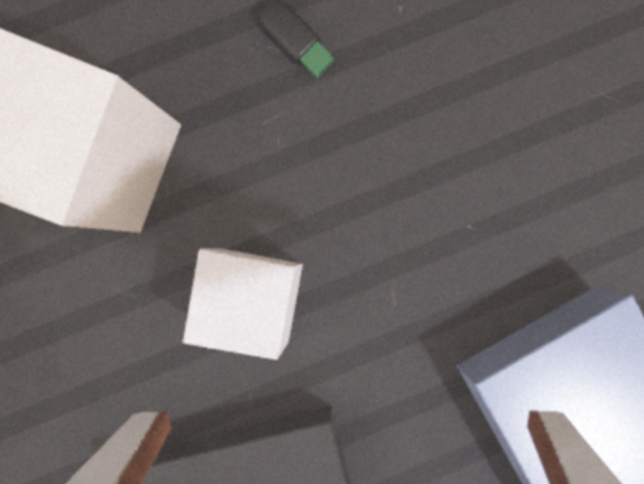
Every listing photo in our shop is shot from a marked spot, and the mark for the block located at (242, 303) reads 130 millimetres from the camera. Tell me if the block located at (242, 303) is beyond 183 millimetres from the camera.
No.
